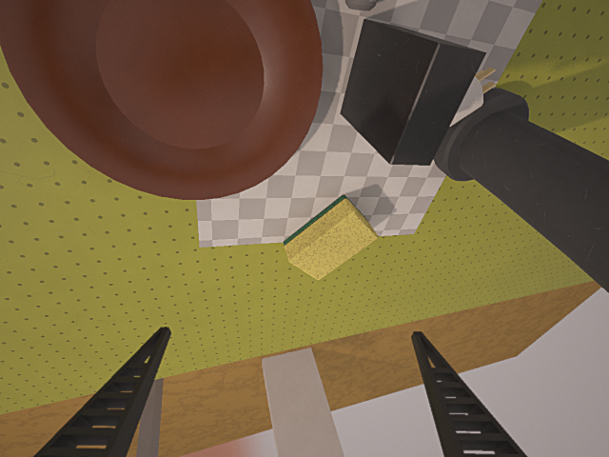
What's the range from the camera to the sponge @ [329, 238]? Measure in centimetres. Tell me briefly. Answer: That's 29.2 centimetres.
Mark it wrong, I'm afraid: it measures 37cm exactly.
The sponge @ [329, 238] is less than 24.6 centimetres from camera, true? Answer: nope
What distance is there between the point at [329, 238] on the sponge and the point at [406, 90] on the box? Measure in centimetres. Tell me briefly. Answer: It comes to 20.2 centimetres.
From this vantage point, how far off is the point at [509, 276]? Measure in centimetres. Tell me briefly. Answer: That's 69.8 centimetres.
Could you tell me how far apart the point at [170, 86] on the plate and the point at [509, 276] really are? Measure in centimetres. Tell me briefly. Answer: Straight line: 79.3 centimetres.
